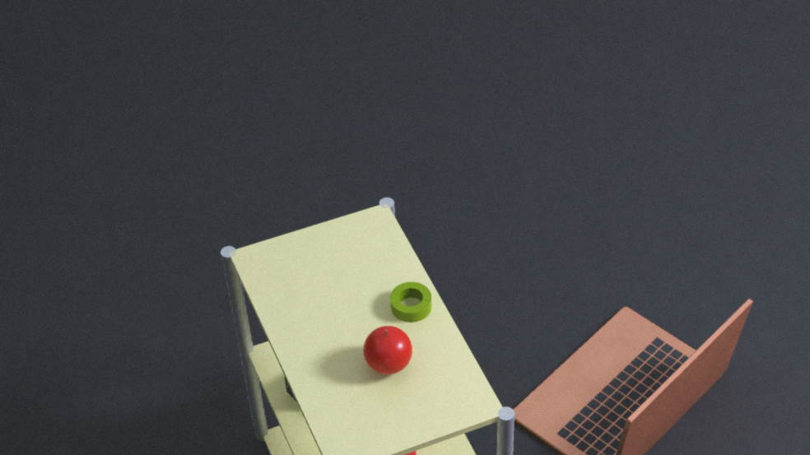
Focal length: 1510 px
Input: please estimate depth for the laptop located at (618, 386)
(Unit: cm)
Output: 245 cm
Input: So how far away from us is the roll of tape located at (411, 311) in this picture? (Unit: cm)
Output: 197 cm
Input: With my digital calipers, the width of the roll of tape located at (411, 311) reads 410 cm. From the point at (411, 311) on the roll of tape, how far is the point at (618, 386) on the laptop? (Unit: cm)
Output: 58 cm
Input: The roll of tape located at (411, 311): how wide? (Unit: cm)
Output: That 410 cm doesn't fit this picture. I'd estimate 5 cm.
